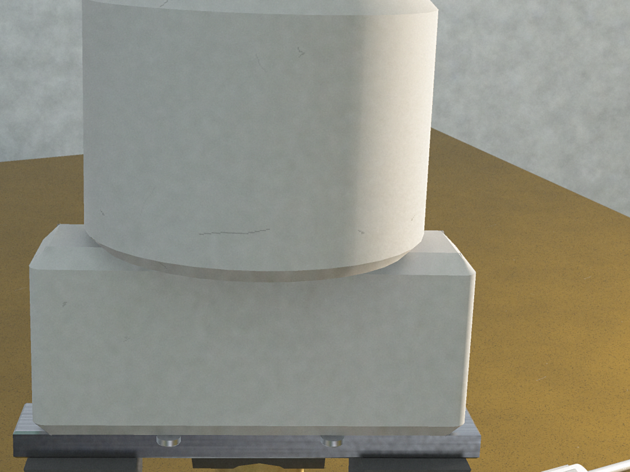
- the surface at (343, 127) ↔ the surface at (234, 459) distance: 428 millimetres.
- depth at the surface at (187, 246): 209 millimetres.
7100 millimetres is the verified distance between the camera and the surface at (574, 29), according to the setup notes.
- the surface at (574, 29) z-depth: 7100 millimetres.
